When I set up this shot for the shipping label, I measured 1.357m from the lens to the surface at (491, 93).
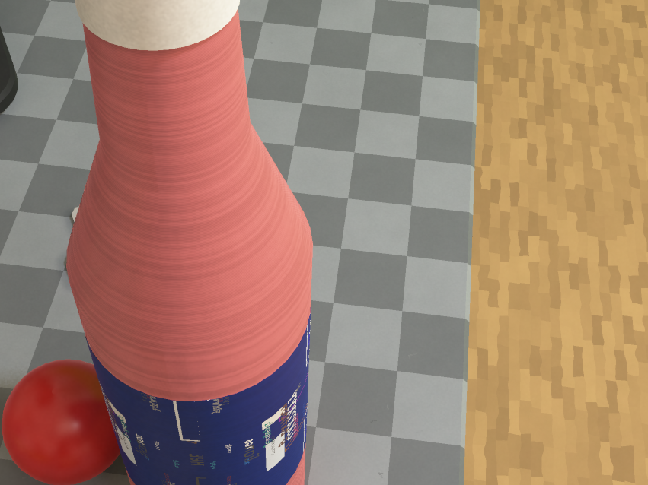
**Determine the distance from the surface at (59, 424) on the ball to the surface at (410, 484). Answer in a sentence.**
It comes to 0.125m.

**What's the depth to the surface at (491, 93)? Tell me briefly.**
1.357m.

